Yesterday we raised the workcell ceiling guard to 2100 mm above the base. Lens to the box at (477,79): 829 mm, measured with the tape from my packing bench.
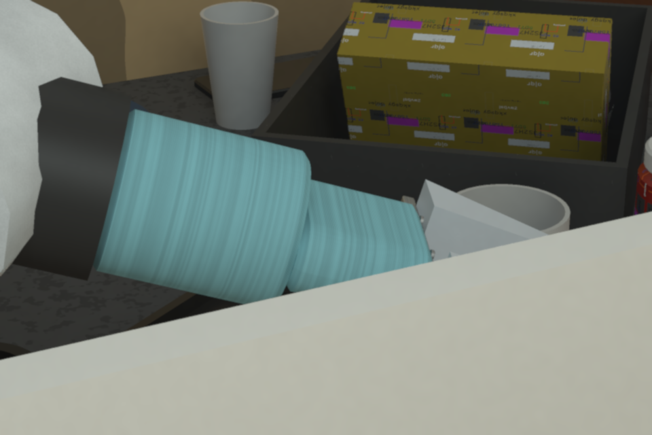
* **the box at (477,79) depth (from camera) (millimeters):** 829
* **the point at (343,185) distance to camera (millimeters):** 770
